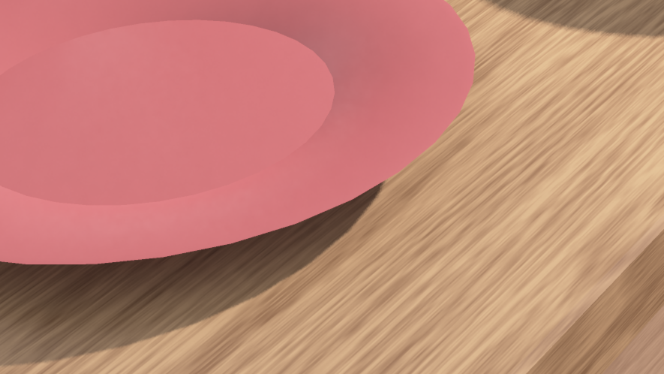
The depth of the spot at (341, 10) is 53.5 cm.
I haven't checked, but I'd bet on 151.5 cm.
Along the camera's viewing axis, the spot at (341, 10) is 53.5 cm out.
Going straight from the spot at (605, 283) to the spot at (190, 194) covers 12 cm.
